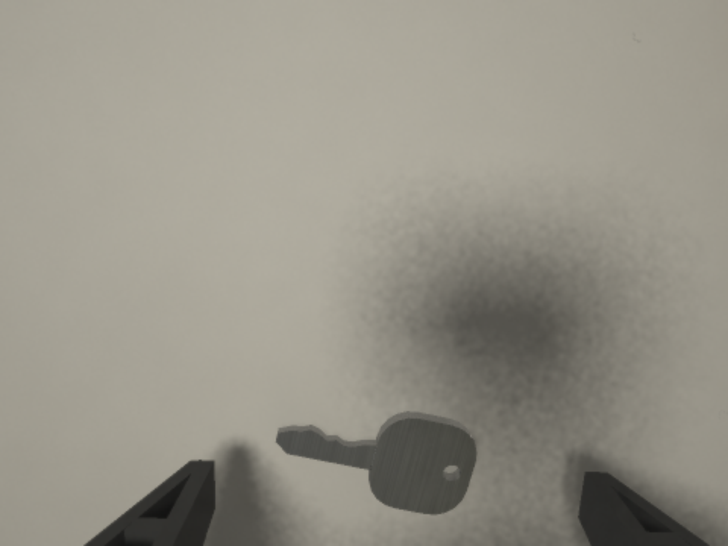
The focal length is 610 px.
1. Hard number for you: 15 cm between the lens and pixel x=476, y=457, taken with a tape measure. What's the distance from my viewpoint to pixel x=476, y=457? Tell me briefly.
Pixel x=476, y=457 sits 15 cm from the camera.
